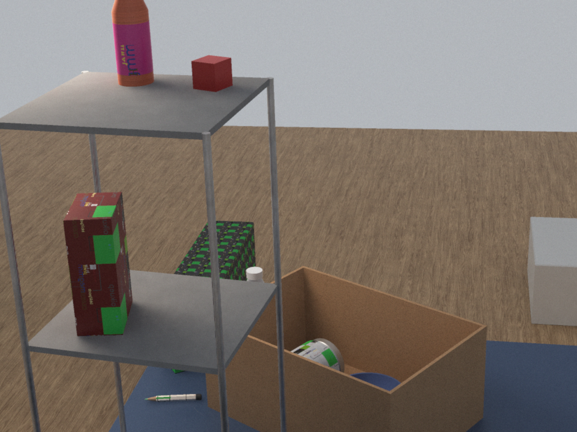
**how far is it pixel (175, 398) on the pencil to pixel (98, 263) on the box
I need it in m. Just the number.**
0.53

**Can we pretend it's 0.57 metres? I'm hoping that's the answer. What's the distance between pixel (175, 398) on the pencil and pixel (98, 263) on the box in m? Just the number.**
0.53

